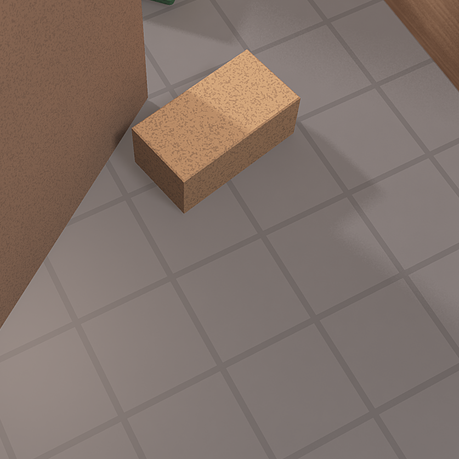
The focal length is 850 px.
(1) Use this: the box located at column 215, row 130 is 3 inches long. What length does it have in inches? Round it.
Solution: 3
